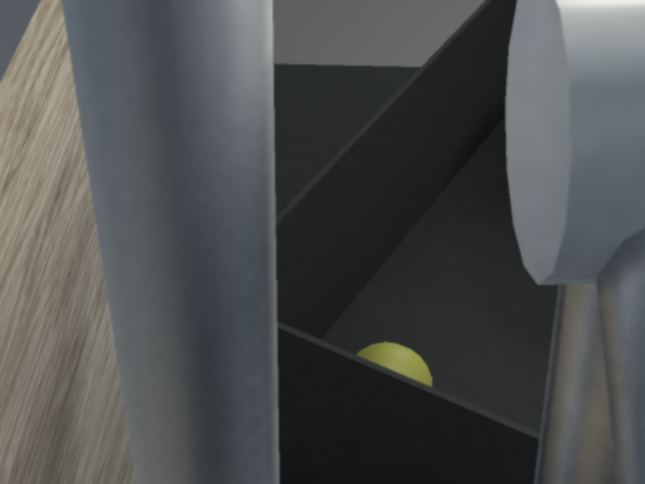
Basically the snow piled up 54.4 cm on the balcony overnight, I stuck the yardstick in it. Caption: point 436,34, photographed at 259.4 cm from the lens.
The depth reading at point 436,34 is 259.4 cm.
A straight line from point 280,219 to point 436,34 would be 186.6 cm long.
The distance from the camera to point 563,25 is 32.5 cm.
